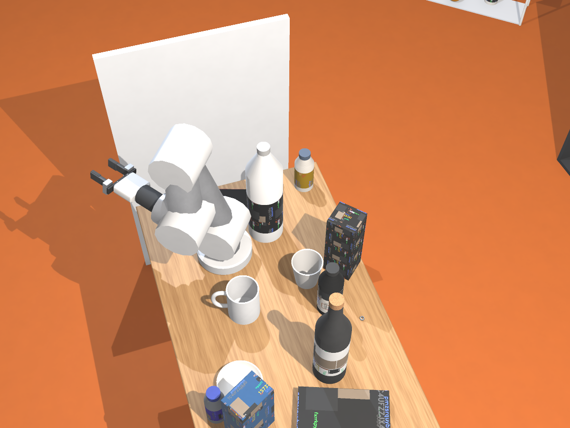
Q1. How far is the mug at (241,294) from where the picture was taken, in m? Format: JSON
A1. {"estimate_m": 1.82}

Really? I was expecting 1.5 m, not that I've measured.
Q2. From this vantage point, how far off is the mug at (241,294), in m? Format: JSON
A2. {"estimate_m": 1.82}

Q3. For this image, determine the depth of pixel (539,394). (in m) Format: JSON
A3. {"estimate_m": 2.39}

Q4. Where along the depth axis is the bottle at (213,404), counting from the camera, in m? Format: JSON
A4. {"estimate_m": 1.58}

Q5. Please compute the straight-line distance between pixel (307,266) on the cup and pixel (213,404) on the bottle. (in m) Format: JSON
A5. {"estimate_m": 0.44}

